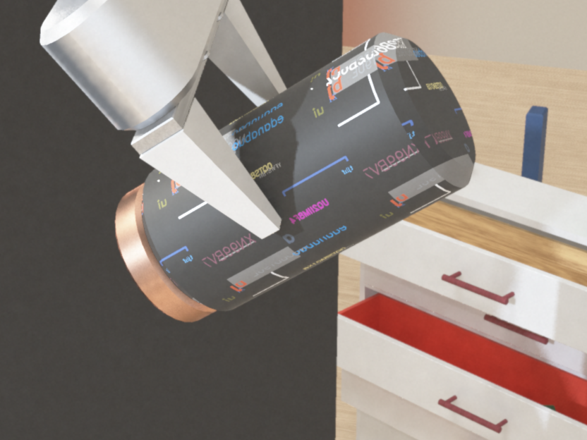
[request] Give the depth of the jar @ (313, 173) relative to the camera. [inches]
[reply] 18.6
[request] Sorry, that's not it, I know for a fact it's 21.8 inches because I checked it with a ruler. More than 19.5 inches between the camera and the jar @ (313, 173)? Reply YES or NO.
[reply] YES.
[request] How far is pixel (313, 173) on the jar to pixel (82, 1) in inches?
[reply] 5.1
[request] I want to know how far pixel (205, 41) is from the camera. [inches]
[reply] 21.2
